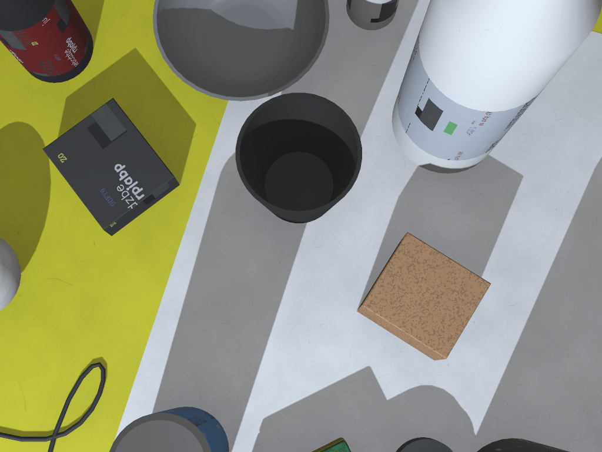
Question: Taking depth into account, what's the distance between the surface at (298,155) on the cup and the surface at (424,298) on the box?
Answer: Straight line: 16cm.

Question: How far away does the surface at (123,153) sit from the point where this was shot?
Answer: 63cm from the camera.

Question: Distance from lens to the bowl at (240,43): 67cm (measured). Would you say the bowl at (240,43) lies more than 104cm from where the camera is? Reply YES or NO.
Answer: NO

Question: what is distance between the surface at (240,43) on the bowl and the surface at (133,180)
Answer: I get 15cm.

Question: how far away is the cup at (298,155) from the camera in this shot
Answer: 65cm from the camera.

